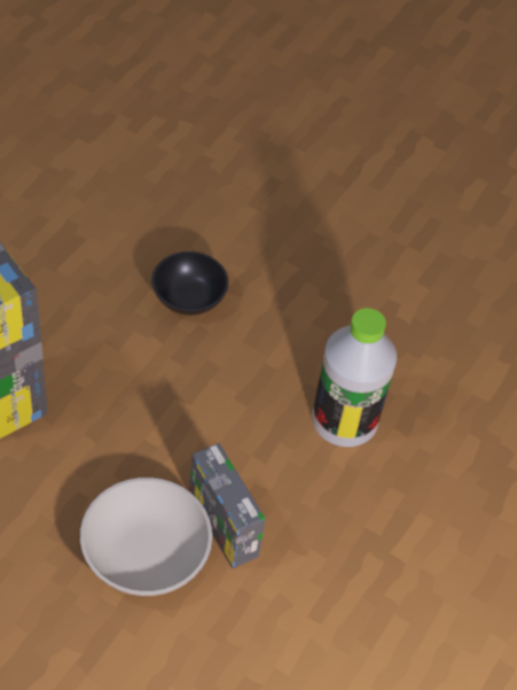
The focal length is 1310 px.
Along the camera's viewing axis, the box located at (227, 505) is 1139 mm out.
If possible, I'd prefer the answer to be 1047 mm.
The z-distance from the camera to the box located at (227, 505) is 1139 mm.
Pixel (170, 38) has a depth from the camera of 1604 mm.
